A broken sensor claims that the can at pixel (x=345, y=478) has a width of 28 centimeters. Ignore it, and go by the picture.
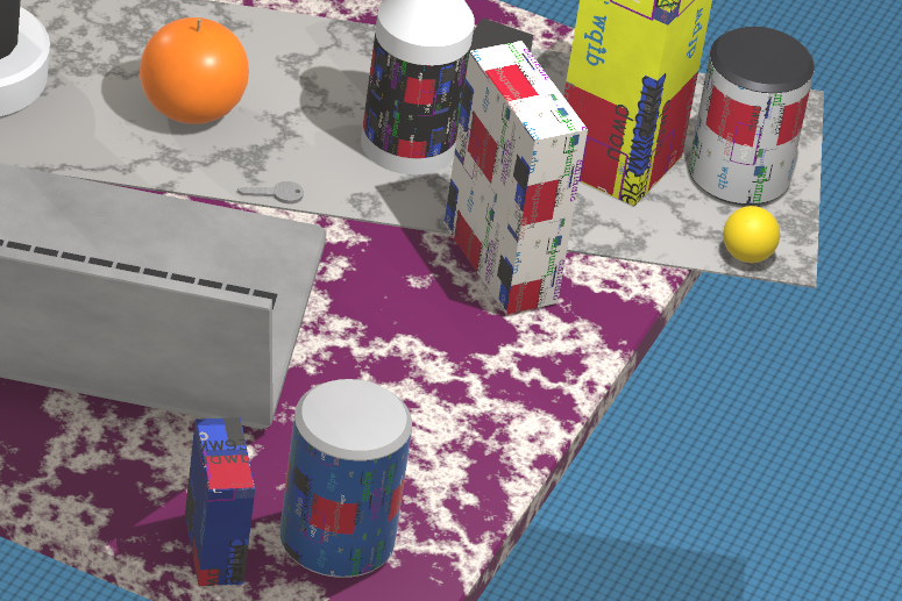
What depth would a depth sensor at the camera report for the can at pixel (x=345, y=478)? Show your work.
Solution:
Real size ≈ 7.3 cm
Edge pixels: (287, 470), (402, 486)
Apparent size = √((402 − 287)² + (486 − 470)²) = 116 px
Focal length ≈ 4410 px
Distance from the camera = focal length × real size / apparent size = 4410 × 7.3 / 116 = 277.5 cm
